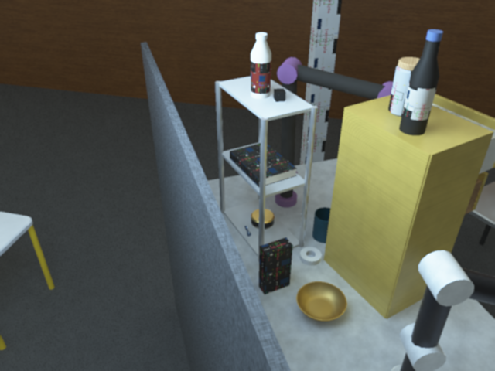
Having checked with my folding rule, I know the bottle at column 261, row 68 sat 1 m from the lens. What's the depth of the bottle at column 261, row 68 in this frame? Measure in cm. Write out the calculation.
Distance from the camera = 100.0 cm (as stated)
Answer: 100.0 cm
